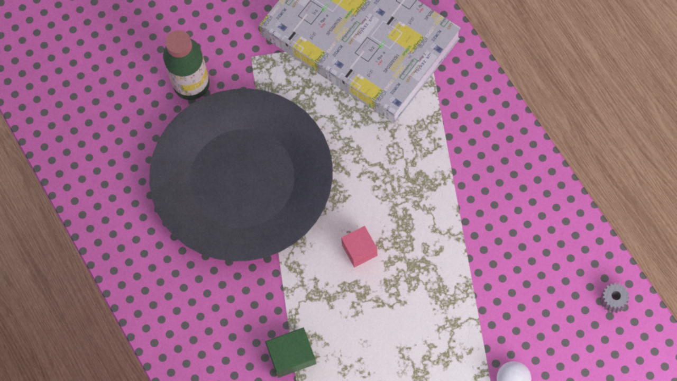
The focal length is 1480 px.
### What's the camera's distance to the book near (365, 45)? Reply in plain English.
185 cm or so.

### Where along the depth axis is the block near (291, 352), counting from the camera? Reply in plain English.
173 cm, roughly.

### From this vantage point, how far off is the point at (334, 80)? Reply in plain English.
Somewhere near 186 cm.

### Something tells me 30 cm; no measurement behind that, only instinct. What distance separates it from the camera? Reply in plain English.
186 cm, roughly.

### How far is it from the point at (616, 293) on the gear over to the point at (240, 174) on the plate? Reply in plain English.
It's about 48 cm.

